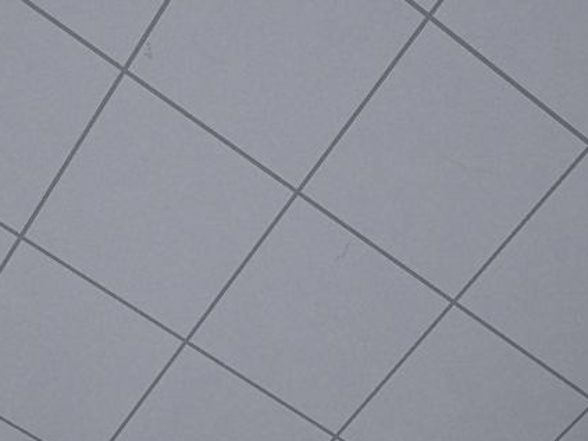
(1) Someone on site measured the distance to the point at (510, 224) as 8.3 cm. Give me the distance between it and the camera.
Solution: 8.3 cm
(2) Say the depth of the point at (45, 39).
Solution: 7.6 cm
